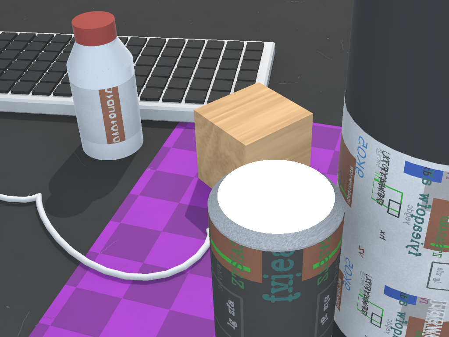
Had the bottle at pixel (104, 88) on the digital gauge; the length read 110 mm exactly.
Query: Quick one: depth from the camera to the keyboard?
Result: ~575 mm
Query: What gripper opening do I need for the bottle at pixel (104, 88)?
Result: ~47 mm
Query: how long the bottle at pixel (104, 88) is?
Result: 110 mm
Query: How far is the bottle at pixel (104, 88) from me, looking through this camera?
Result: ~464 mm
